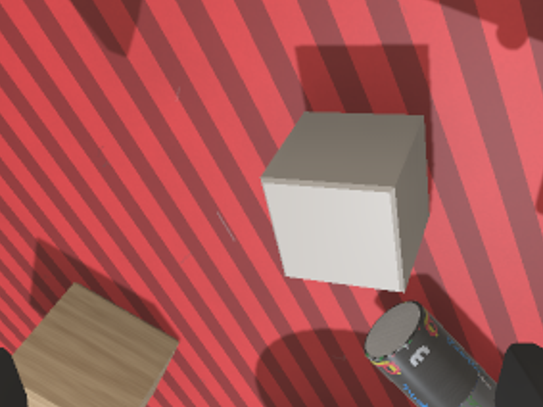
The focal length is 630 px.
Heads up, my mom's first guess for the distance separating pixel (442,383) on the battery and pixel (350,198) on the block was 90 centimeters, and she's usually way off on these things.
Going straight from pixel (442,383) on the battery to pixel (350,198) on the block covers 7 centimeters.
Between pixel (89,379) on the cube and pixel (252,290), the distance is 6.6 centimeters.
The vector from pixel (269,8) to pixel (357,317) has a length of 9.7 centimeters.
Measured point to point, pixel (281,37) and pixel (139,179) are 7 centimeters apart.
